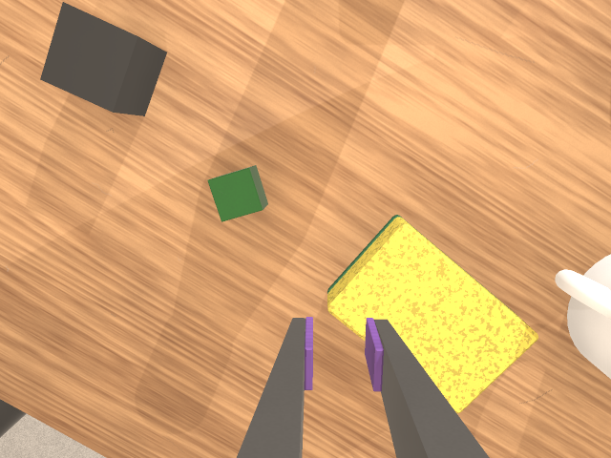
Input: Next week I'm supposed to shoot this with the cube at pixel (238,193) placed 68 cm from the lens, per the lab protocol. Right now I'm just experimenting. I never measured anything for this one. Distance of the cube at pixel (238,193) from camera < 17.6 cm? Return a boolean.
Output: False
